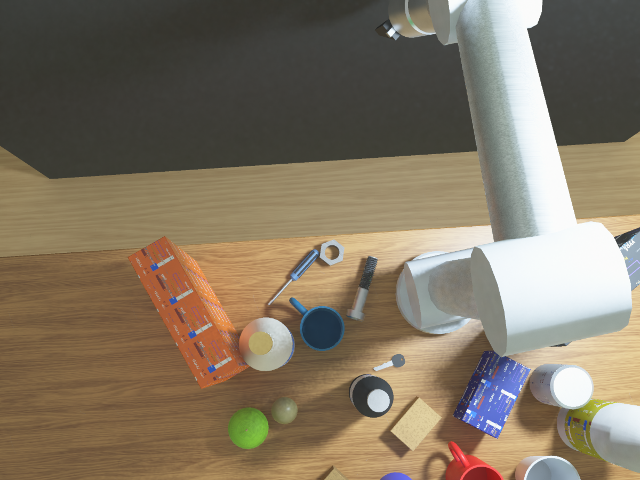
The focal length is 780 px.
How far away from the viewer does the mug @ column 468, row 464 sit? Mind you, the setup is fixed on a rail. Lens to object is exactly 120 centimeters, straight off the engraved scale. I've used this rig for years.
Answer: Depth: 120 centimeters.
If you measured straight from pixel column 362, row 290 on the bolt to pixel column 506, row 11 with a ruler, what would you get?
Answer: Straight line: 56 centimeters.
